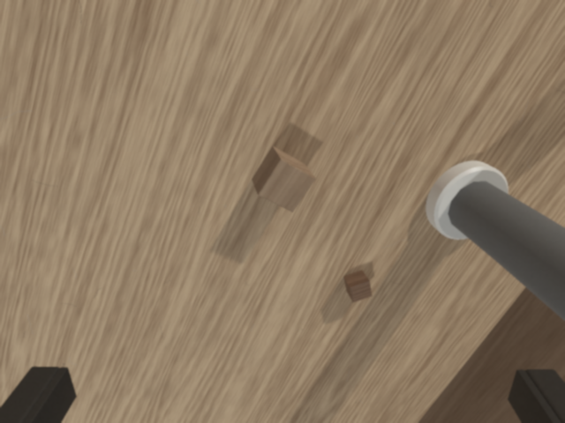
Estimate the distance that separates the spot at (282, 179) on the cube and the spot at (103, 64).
171mm
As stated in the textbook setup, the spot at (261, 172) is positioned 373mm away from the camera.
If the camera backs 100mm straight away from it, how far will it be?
473mm
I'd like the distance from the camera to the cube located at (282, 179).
354mm
